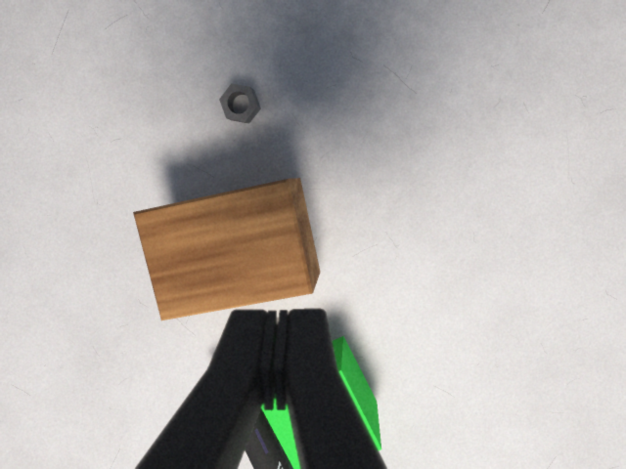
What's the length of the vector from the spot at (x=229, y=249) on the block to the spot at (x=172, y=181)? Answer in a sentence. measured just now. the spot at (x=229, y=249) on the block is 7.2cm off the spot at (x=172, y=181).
The vector from the spot at (x=229, y=249) on the block to the spot at (x=172, y=181) has a length of 7.2cm.
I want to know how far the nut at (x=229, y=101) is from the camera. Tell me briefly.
Measured from the camera, the nut at (x=229, y=101) is 22.5cm away.
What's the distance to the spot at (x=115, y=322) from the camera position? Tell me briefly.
The depth of the spot at (x=115, y=322) is 25.6cm.
